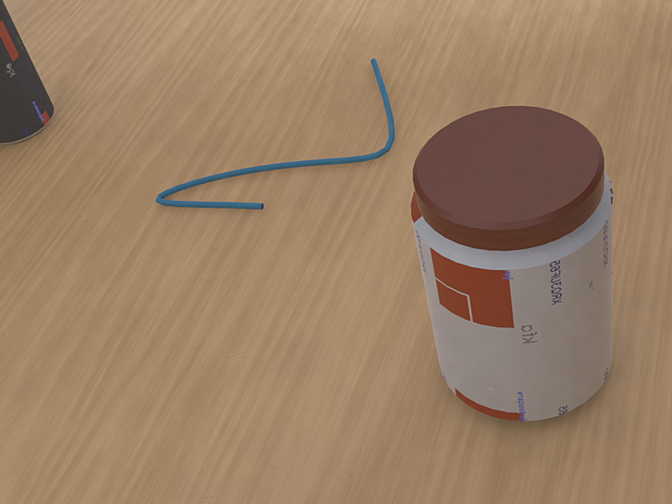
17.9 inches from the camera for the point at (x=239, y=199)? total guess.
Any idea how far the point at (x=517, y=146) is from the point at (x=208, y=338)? approximately 8.3 inches
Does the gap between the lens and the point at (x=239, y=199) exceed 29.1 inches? nope
